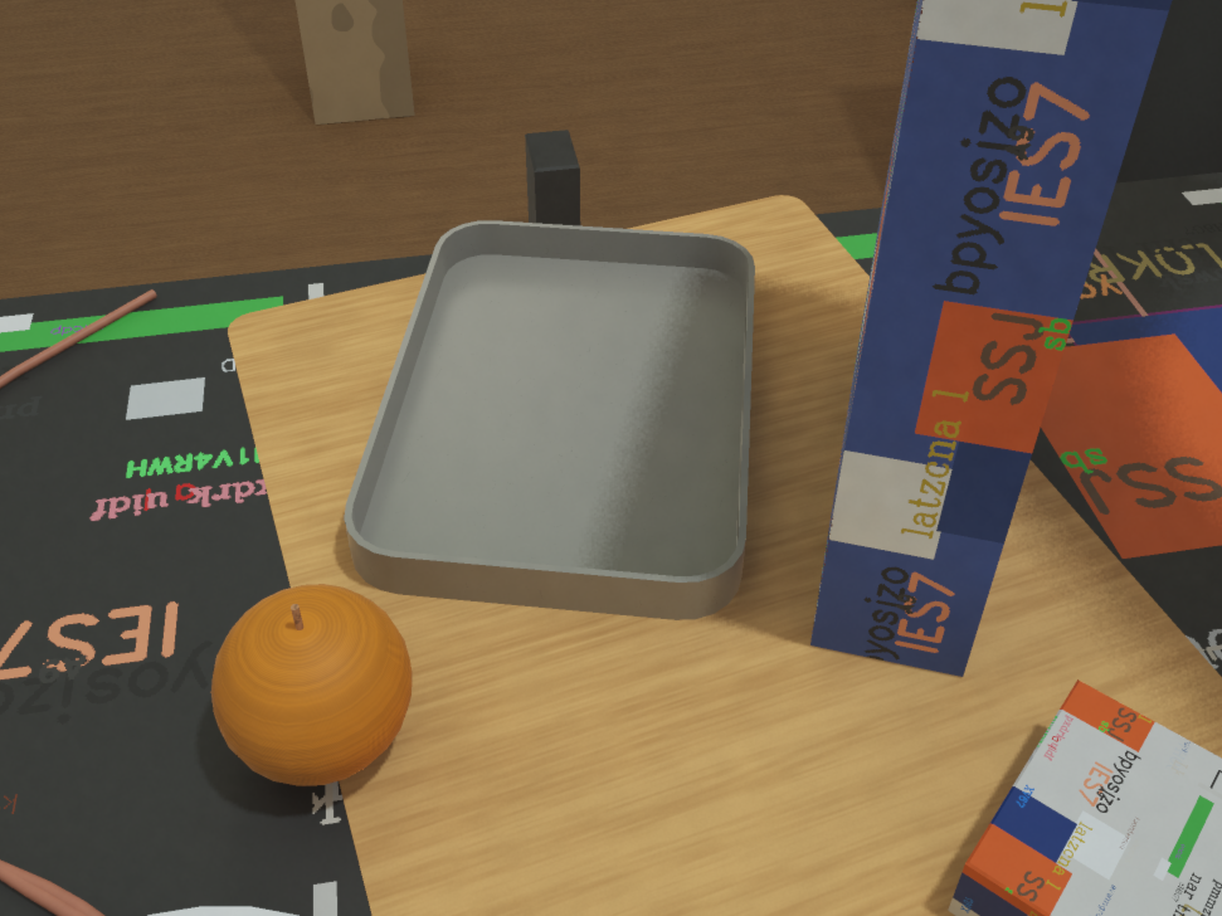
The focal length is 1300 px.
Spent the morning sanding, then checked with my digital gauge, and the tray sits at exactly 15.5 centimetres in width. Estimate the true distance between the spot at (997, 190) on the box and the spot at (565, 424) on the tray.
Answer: about 25.9 centimetres
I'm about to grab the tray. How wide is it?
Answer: 15.5 centimetres
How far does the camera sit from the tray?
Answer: about 55.5 centimetres
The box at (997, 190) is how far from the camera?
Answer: about 33.3 centimetres
